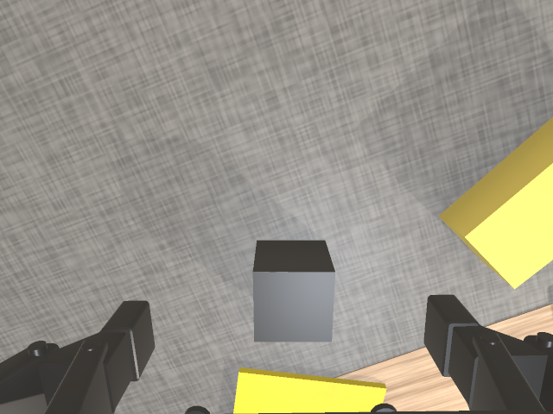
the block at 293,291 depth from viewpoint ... 20.9 centimetres
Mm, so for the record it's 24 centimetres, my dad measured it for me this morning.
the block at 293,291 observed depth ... 24 centimetres
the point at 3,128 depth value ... 26 centimetres
